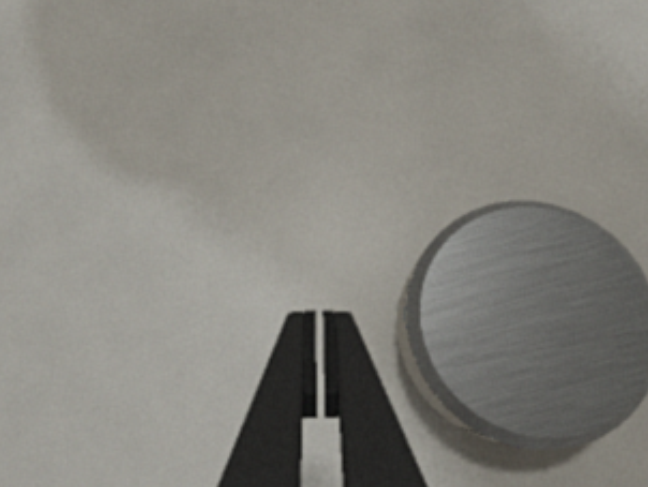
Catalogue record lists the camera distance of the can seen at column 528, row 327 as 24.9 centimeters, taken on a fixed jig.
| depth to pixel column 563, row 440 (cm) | 23.7 |
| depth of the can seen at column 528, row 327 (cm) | 24.9 |
